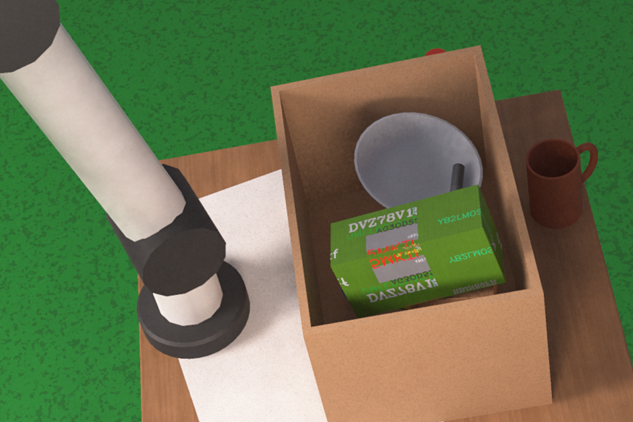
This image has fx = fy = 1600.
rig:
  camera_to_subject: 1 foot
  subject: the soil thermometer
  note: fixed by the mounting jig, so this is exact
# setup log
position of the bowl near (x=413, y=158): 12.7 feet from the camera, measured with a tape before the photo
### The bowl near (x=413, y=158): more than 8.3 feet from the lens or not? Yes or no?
Yes

